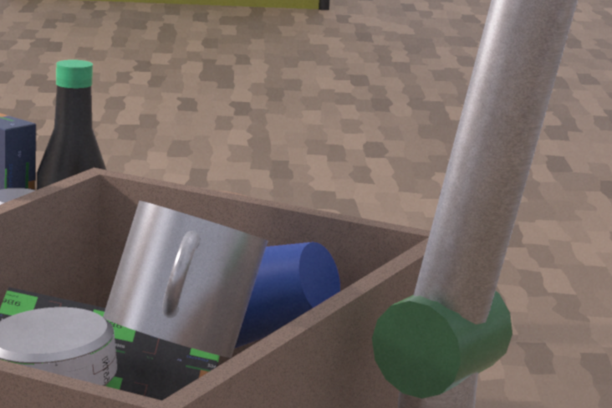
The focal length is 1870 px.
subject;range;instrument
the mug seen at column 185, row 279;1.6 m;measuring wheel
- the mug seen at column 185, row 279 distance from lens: 1.6 m
